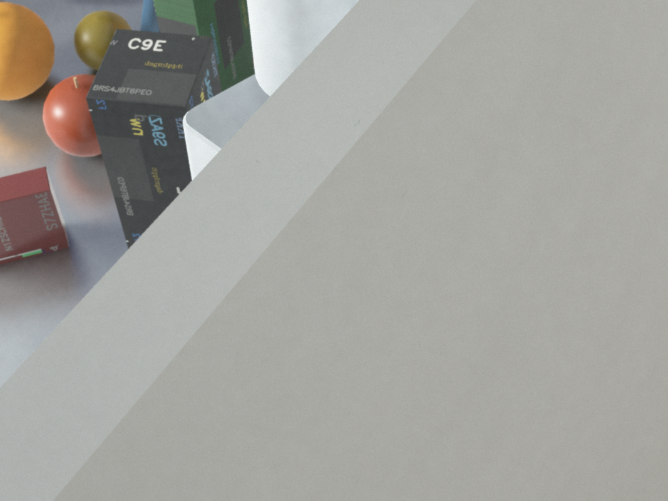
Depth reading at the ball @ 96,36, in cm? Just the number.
108.9
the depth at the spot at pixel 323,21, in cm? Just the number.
29.7
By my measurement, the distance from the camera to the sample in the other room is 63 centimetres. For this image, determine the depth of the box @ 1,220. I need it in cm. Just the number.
95.7
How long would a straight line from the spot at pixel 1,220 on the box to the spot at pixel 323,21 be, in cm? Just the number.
70.4
